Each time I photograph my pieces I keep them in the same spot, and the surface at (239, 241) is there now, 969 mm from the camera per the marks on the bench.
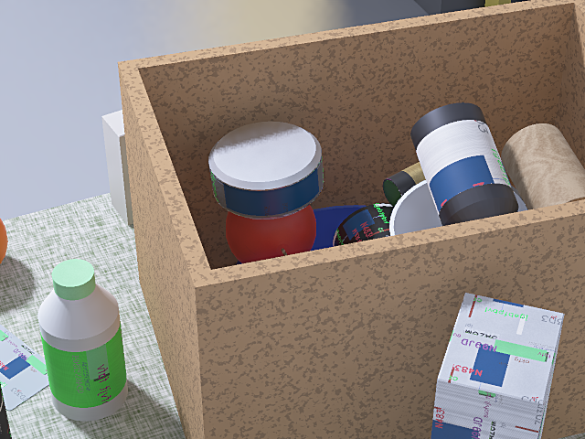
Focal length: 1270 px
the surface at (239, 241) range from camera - 969 mm
